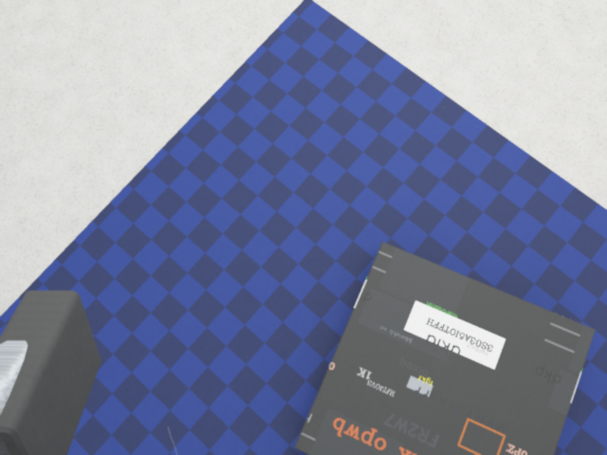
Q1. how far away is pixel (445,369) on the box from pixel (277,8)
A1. 136.1 centimetres

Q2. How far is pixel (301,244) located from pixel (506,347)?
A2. 16.2 centimetres

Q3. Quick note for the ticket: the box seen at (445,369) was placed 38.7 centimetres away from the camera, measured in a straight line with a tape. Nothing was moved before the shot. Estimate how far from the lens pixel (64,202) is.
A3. 151.4 centimetres

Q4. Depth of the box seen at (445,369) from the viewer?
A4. 38.7 centimetres

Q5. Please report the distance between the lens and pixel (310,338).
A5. 43.1 centimetres

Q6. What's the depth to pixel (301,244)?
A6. 45 centimetres

